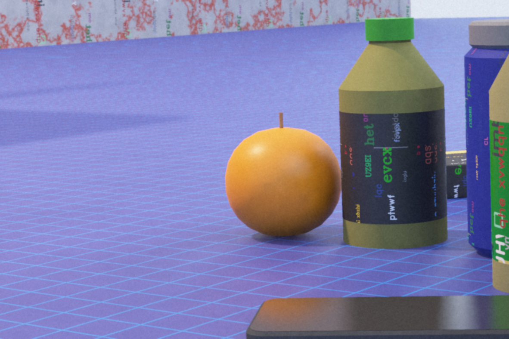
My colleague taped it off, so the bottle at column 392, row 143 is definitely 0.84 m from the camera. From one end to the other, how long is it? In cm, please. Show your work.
Distance from the camera ≈ 84.0 cm (from the question)
Opposite edges: (389, 17), (396, 248)
Apparent size = √((396 − 389)² + (248 − 17)²) = 231 px
Focal length ≈ 1400 px
Physical size = distance from the camera × apparent size ÷ focal length = 84.0 × 231 ÷ 1400 = 13.9 cm
